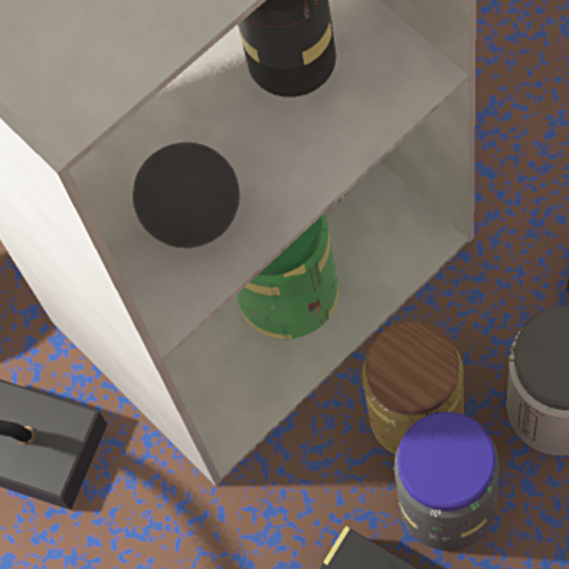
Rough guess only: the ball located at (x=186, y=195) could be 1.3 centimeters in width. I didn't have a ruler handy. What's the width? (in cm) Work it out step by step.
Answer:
Distance ≈ 108.4 cm
Endpoints: (133, 195), (239, 195)
Size in the image = 239 − 133 = 106 px
Focal length ≈ 1760 px
Physical size = distance × size in the image ÷ focal length = 108.4 × 106 ÷ 1760 = 6.5 cm
